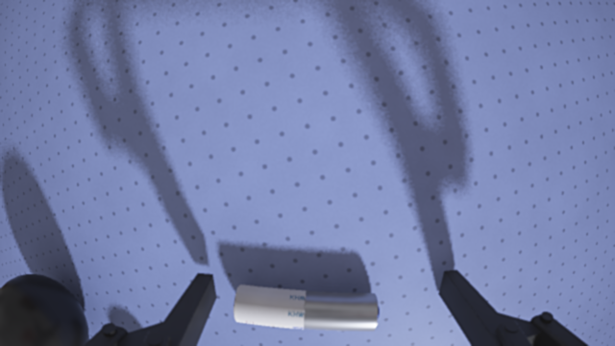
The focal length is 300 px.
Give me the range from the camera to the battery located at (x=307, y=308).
3.7 inches or so.

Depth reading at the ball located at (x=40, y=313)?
The depth is 3.2 inches.

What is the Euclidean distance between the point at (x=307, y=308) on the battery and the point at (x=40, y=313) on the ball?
~4.6 inches

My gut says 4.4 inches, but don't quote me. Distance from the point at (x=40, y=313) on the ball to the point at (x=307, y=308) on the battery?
Looks like 4.6 inches.

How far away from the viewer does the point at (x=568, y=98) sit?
I'd say 3.5 inches.

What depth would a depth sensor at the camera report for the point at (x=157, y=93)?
I'd say 3.9 inches.

